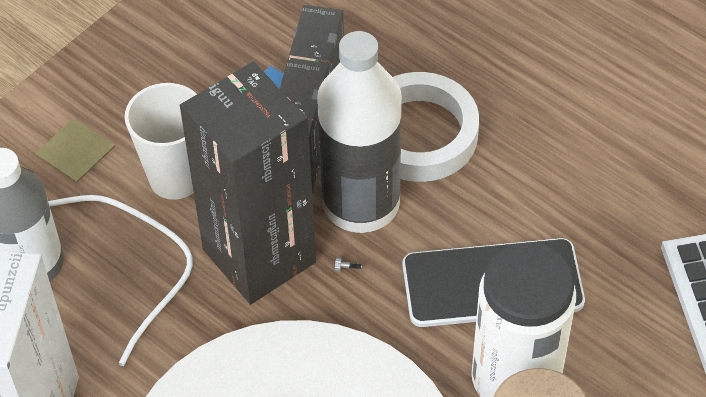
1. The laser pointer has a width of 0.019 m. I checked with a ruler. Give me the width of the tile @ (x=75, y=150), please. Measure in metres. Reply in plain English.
Looks like 0.05 m.
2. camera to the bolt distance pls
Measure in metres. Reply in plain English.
That's 1.41 m.
